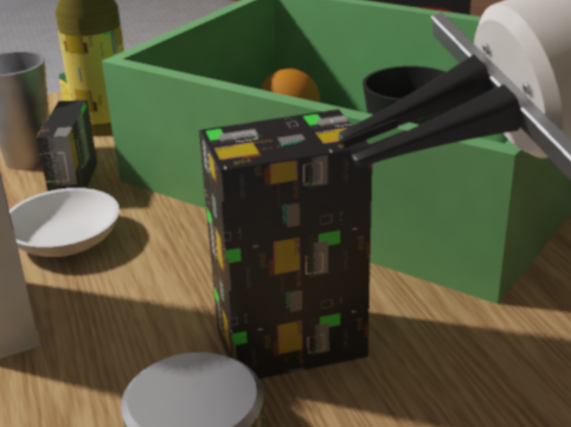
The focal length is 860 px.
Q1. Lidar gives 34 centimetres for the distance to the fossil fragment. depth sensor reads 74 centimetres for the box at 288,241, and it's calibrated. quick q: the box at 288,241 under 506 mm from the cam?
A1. no

